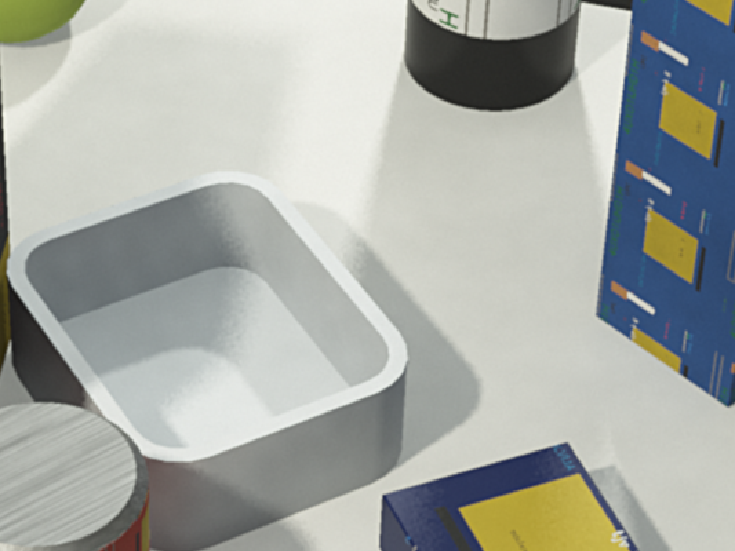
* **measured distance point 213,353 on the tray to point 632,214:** 174 mm
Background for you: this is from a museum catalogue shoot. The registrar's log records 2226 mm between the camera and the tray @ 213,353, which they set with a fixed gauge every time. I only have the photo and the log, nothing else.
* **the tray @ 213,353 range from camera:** 2226 mm
